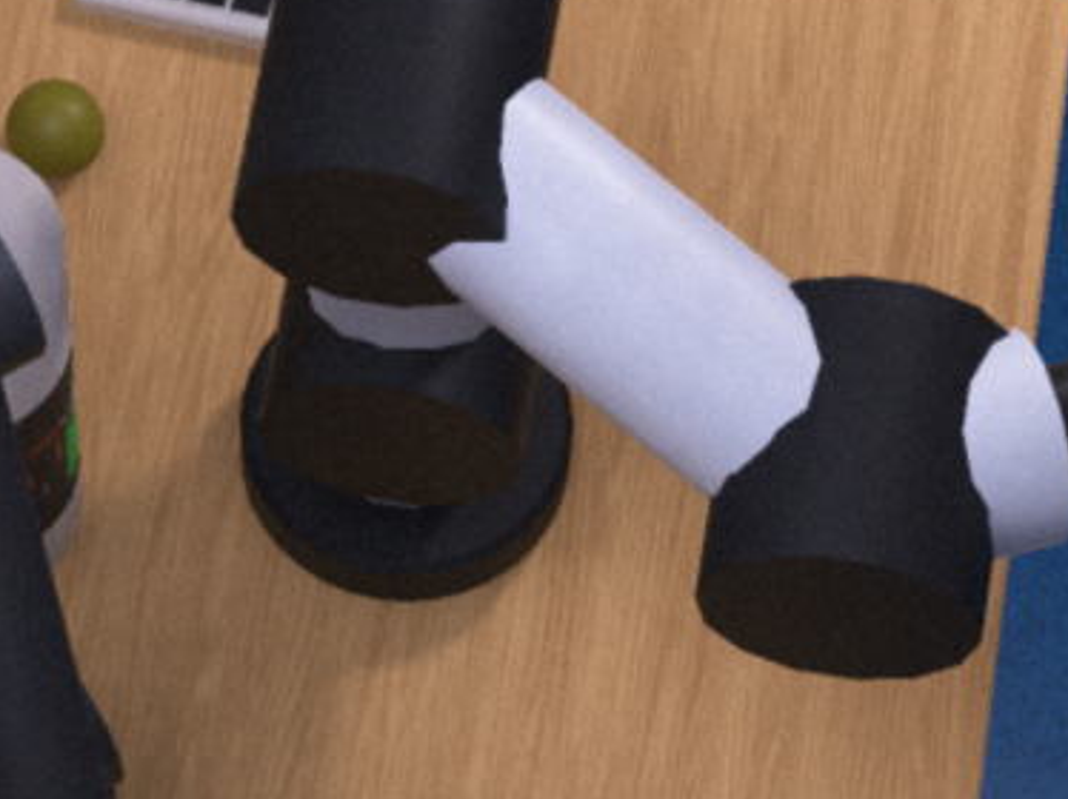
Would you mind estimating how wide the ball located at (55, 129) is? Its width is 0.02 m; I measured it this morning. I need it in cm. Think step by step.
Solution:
Physical size = 2.0 cm, as given
So the width is 2.0 cm.
